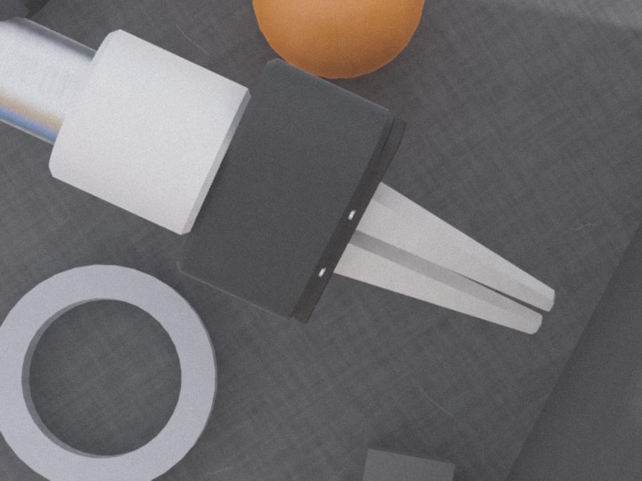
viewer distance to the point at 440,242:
78 cm
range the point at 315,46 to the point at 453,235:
12 cm
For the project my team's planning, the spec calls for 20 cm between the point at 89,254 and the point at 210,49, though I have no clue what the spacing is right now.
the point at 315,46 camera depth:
83 cm
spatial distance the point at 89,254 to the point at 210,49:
12 cm
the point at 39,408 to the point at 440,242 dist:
23 cm
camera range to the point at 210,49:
90 cm
